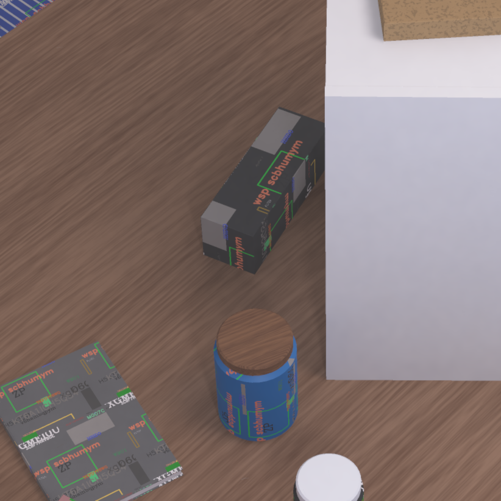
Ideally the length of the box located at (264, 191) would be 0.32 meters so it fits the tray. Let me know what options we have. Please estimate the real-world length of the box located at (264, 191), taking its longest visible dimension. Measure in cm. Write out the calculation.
Depth ~ 230.0 cm
Edge pixels: (218, 259), (312, 119)
Apparent size = sqrt((312 - 218)**2 + (259 - 119)**2) = 169 px
Focal length ~ 1930 px
Physical size = depth * apparent size / focal length = 230.0 * 169 / 1930 = 20.1 cm
